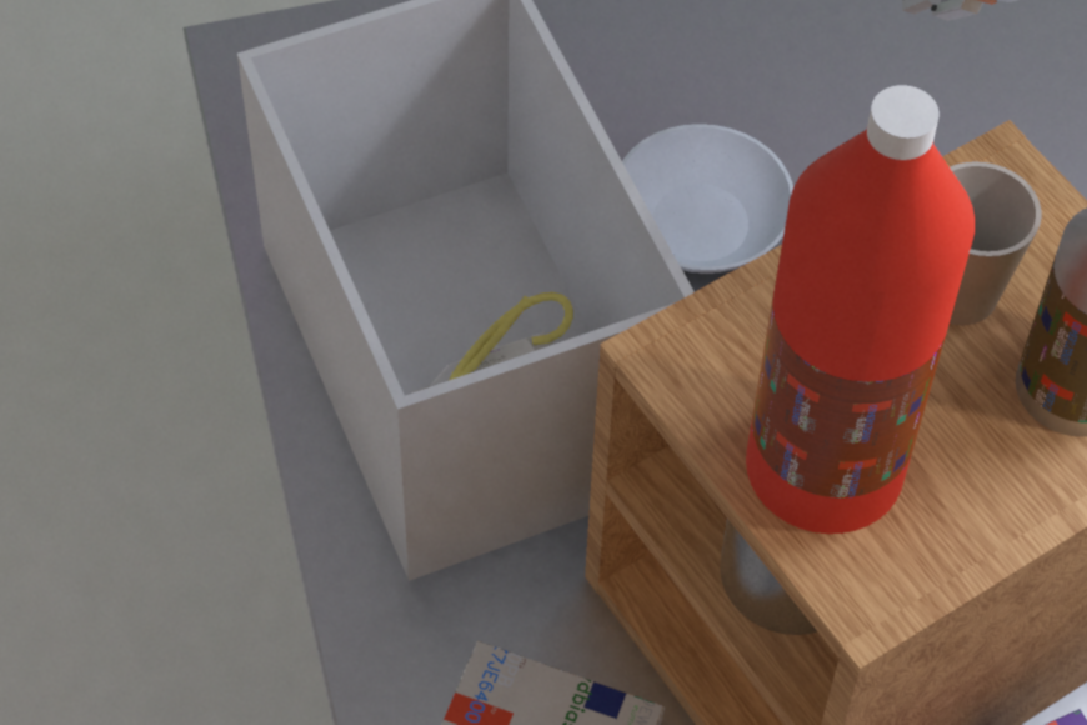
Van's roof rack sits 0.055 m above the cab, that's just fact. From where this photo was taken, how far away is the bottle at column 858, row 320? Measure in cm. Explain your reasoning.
True span ≈ 8.6 cm
Edge pixels: (774, 284), (945, 333)
Span in pixels = √((945 − 774)² + (333 − 284)²) = 178 px
Focal length ≈ 2350 px
Distance = focal length × true span ÷ span in pixels = 2350 × 8.6 ÷ 178 = 113.5 cm
